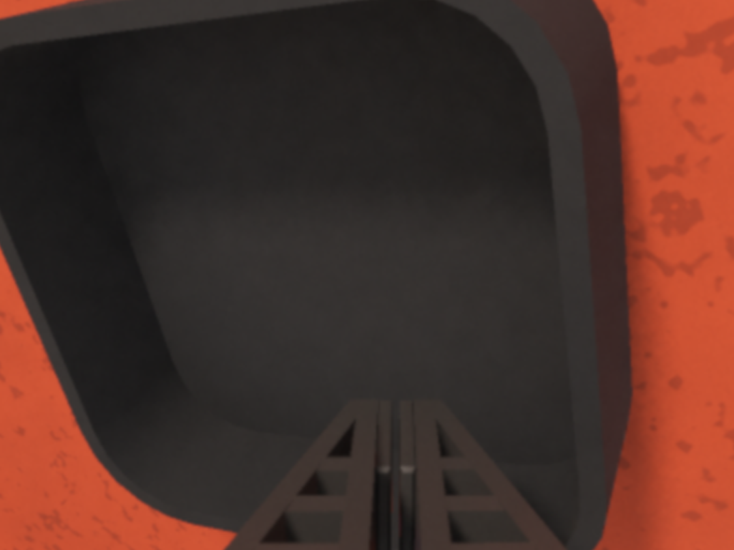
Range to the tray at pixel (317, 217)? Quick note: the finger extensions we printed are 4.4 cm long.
It's about 14.7 cm away.
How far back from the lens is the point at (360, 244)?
Close to 14.6 cm.
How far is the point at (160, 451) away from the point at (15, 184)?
My estimate is 6.6 cm.
